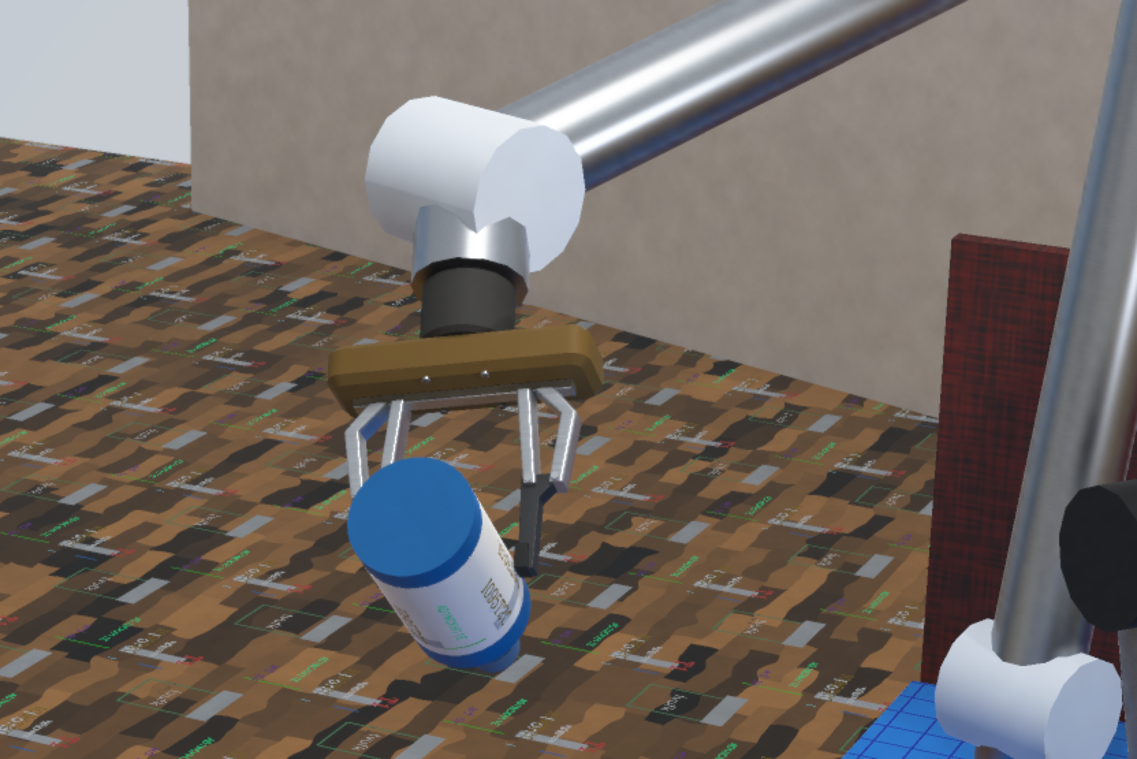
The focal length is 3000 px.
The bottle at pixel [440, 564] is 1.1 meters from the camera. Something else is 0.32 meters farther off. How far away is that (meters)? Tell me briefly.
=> That would be 1.42 meters.
